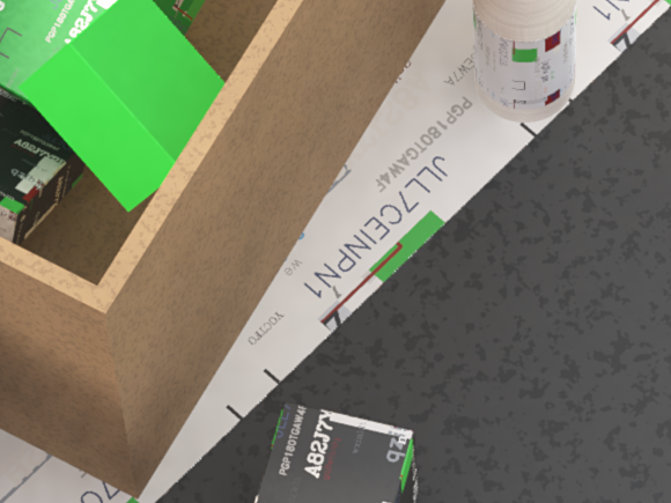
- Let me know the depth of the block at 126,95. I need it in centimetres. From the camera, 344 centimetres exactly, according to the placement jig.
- 344 centimetres
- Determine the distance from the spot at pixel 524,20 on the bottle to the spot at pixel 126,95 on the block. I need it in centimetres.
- 28 centimetres
